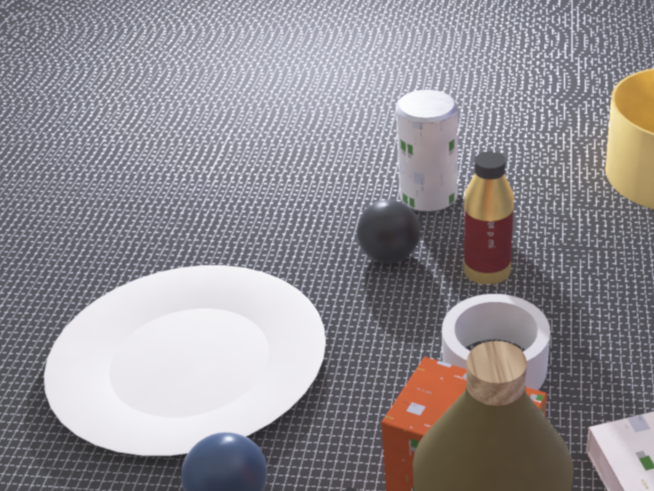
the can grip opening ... 6.5 cm
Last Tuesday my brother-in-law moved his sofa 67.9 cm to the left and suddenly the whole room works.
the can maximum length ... 13.3 cm
